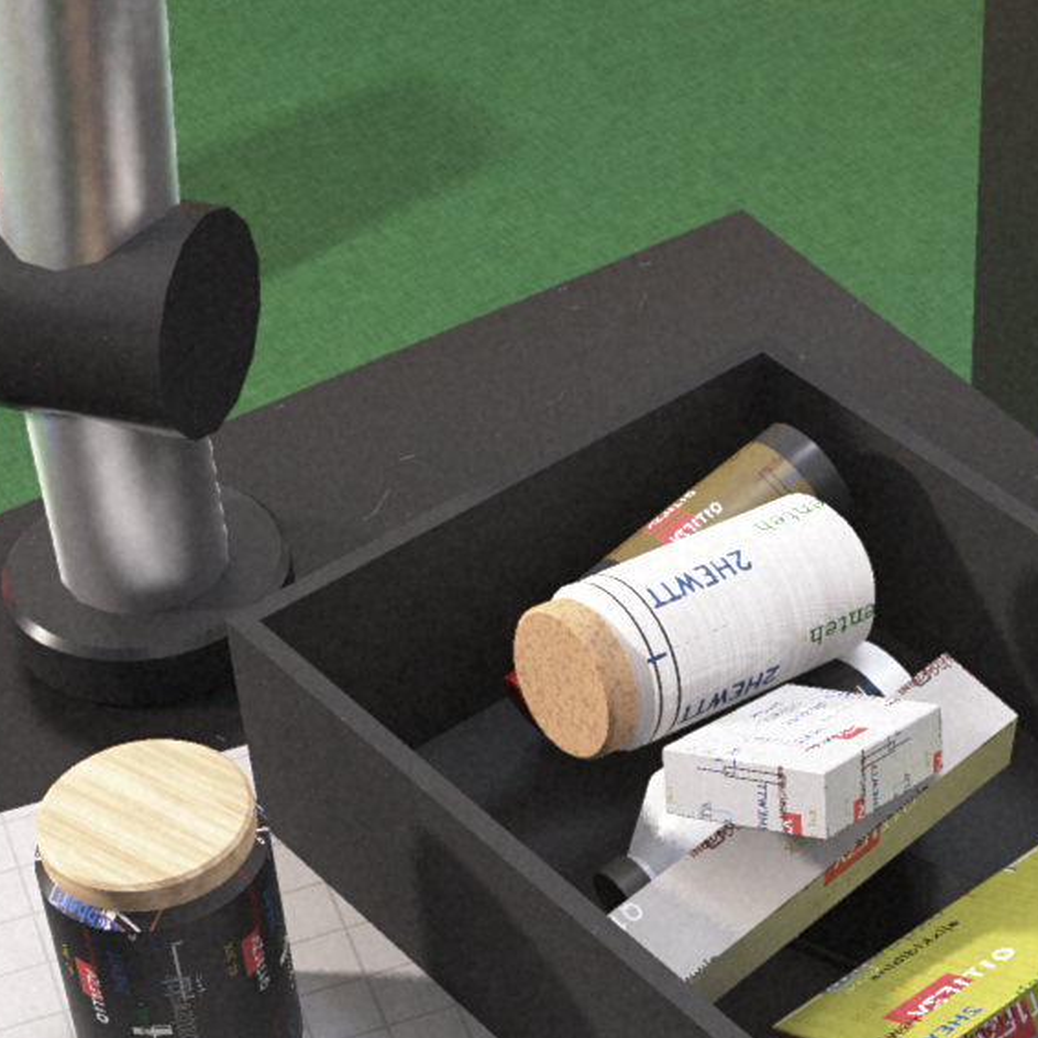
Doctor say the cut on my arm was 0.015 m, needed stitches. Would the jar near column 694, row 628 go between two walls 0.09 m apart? Yep
